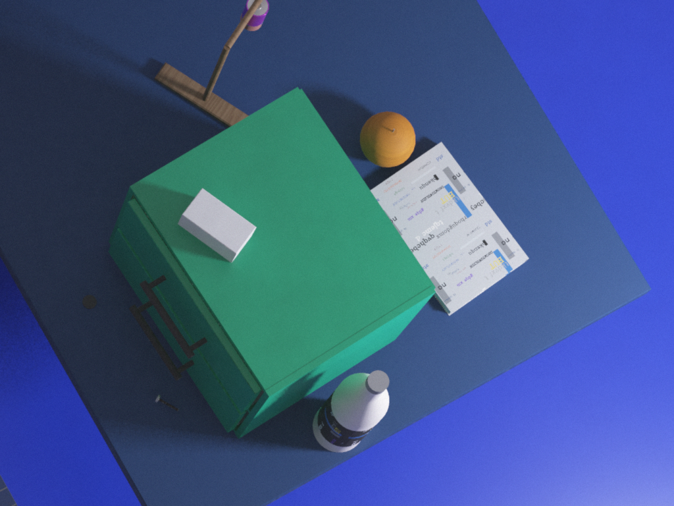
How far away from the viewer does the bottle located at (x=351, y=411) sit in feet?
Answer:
12.7ft from the camera.
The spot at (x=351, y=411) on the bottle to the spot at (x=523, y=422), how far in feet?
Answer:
My estimate is 3.2ft.
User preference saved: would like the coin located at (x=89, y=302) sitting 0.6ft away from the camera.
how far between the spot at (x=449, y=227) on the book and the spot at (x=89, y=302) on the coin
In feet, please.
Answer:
I'd say 1.8ft.
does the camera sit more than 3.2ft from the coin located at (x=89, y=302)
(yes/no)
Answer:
Yes.
